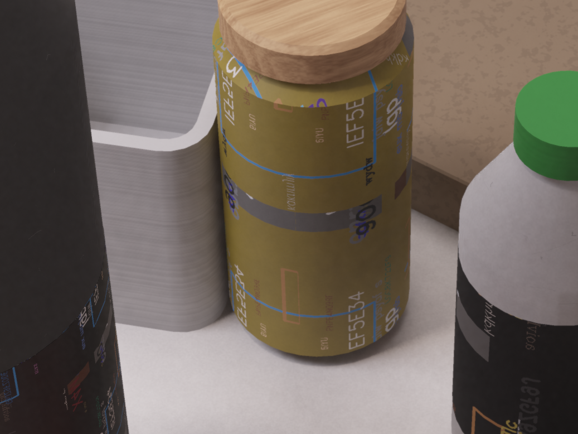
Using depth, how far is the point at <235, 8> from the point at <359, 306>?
0.118 metres.
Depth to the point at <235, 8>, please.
0.666 metres.
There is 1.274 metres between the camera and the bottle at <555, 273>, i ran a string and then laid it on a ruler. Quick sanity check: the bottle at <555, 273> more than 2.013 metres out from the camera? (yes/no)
No.
